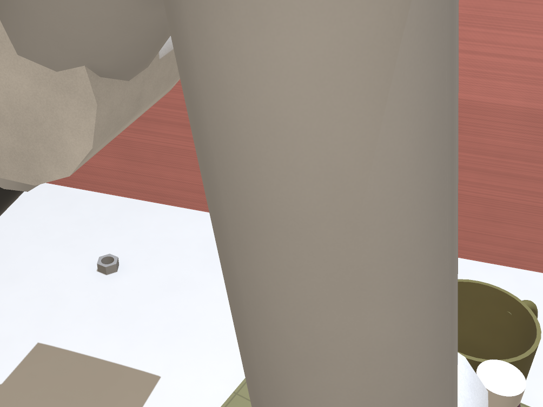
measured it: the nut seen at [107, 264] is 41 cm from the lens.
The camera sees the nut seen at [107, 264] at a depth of 41 cm.
